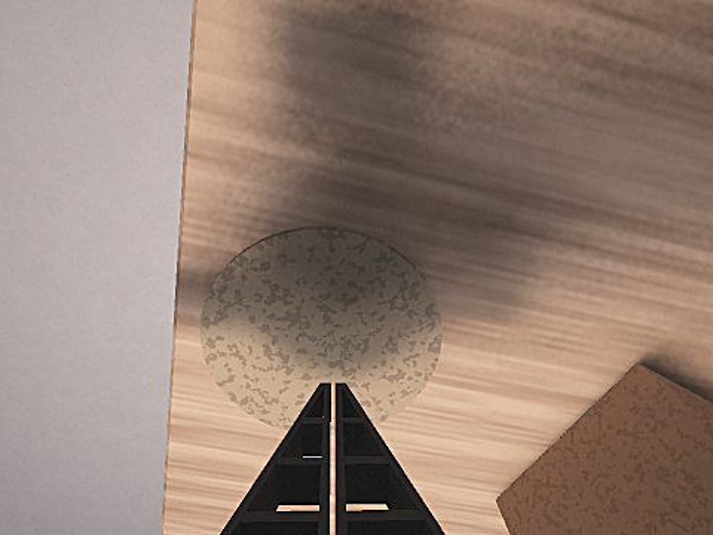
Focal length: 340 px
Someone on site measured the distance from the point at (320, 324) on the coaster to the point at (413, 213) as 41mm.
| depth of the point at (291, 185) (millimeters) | 88 |
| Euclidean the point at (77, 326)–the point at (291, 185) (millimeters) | 1030 |
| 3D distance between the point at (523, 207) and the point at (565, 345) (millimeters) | 48 |
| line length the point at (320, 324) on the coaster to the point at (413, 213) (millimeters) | 41 |
